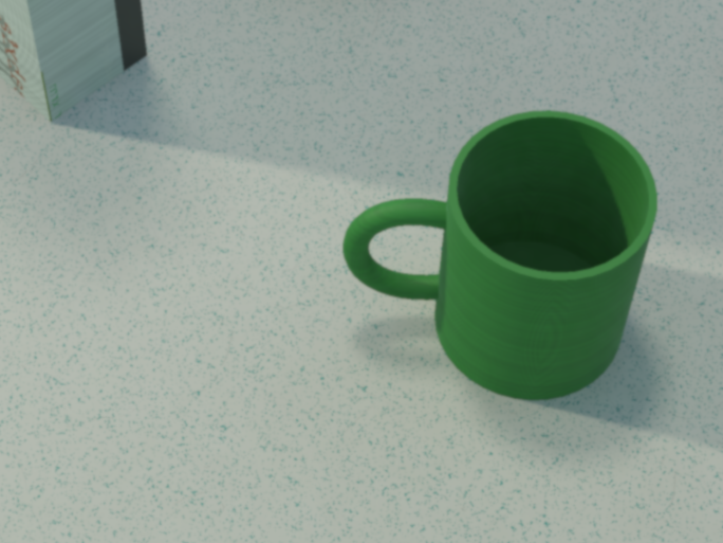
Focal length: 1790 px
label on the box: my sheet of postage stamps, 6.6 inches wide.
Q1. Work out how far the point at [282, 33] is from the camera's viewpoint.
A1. Around 30.7 inches.

